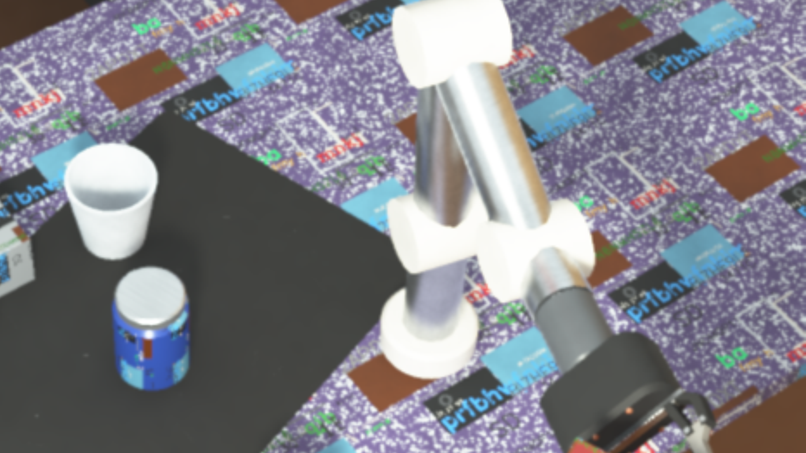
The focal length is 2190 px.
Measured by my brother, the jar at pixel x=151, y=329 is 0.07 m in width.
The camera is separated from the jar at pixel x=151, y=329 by 2.09 m.
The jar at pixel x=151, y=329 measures 0.07 m across.
